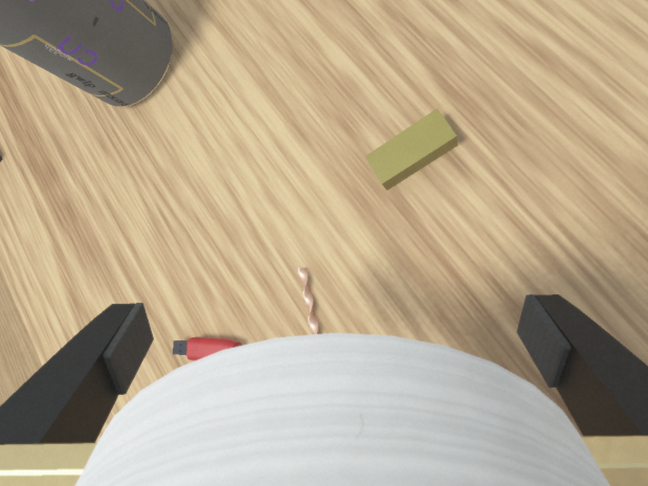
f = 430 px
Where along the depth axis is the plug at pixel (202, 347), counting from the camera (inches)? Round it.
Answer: Approx. 10 inches.
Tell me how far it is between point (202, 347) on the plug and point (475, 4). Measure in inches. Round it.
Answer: Approx. 10 inches.
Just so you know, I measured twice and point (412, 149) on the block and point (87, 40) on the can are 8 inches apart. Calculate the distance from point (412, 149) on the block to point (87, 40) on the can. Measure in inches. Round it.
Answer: 8 inches.
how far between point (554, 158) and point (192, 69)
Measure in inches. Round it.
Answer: Approx. 10 inches.
